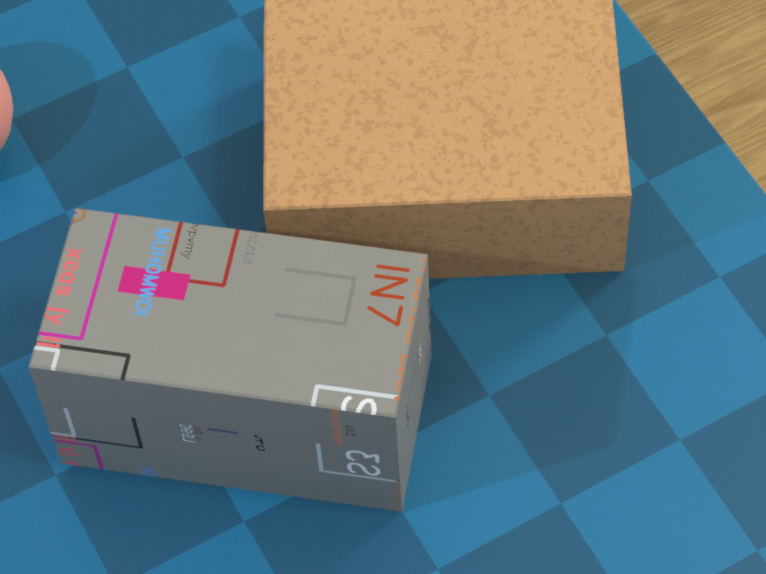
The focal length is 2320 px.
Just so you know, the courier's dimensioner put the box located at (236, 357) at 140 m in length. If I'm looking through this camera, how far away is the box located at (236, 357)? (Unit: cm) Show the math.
140 m can't be right, so I'll go by the picture.
Actual size ≈ 14.1 cm
Edges: (39, 329), (426, 384)
Size in pixels = √((426 − 39)² + (384 − 329)²) = 391 px
Depth = focal length × actual size / size in pixels = 2320 × 14.1 / 391 = 83.7 cm
